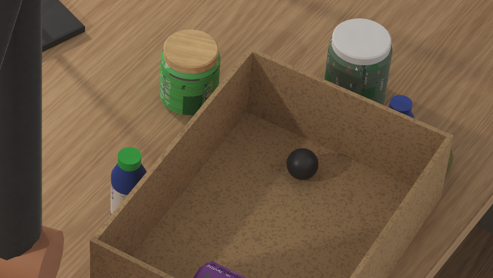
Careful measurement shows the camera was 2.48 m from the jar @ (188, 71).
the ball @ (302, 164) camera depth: 2.43 m
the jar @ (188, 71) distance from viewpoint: 2.48 m
